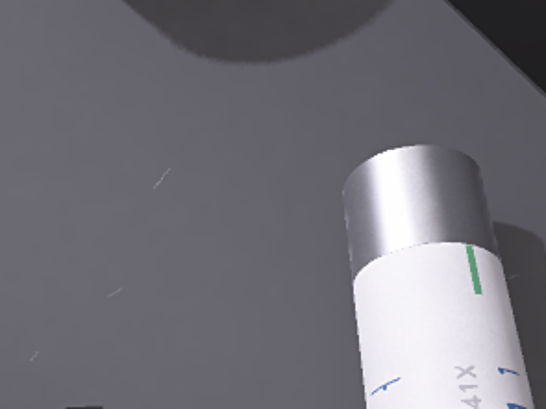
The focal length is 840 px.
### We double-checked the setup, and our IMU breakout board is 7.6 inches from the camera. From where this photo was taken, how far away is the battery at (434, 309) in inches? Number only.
6.5

